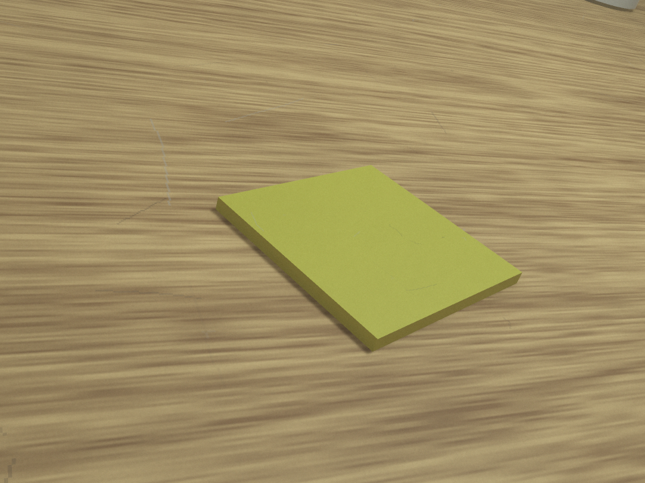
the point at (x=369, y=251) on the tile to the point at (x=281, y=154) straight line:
6.5 centimeters.
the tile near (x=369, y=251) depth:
20.9 centimeters.
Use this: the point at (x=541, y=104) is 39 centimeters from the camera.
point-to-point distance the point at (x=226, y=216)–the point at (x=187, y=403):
7.5 centimeters.
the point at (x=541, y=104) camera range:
39 centimeters.
